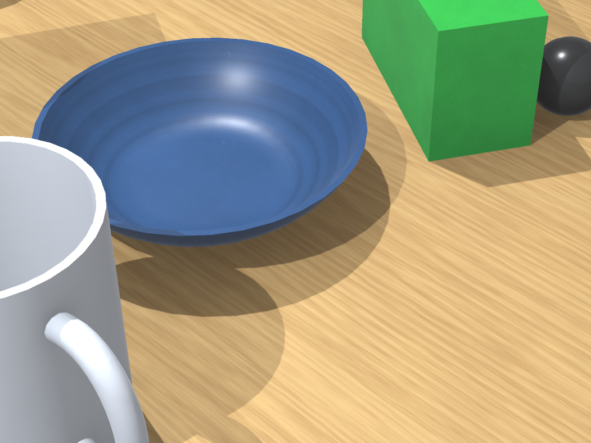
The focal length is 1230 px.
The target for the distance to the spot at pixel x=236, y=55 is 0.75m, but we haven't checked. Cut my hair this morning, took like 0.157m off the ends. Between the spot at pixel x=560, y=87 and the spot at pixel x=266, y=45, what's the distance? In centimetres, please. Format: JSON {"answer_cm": 13.7}
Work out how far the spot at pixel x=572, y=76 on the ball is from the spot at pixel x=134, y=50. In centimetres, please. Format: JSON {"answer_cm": 20.2}
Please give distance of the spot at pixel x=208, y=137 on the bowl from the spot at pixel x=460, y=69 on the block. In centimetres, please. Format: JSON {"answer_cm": 12.1}
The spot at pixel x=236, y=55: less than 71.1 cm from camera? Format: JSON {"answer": true}
